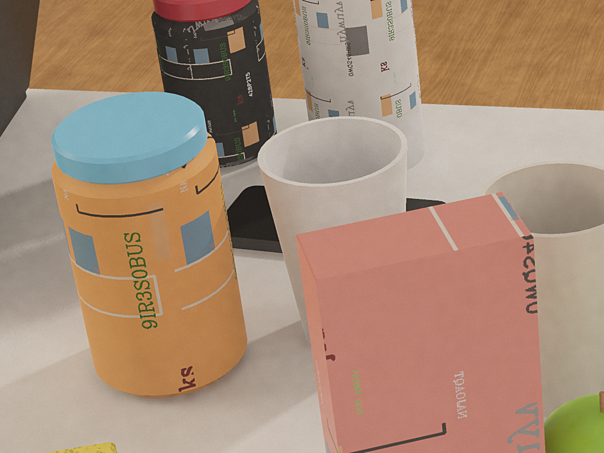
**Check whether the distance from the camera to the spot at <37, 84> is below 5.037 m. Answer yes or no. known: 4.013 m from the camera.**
yes

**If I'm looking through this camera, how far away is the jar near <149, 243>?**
The camera is 1.046 m from the jar near <149, 243>.

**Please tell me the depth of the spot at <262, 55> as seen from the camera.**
It's 1.383 m away.

